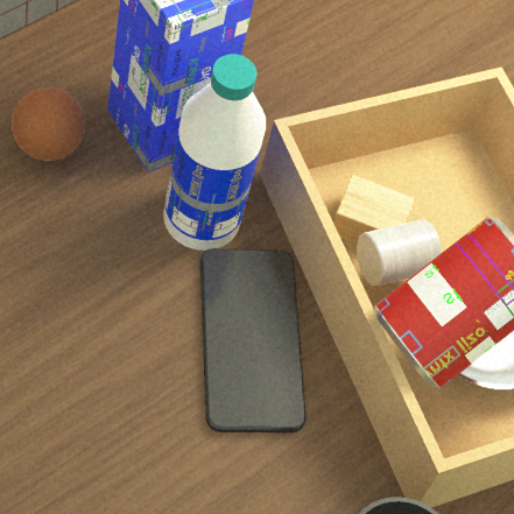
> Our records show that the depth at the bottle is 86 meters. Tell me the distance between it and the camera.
About 1.058 meters, going by the photo. Is 86 meters a typo?
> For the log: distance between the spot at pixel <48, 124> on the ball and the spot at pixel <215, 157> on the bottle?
About 0.156 meters
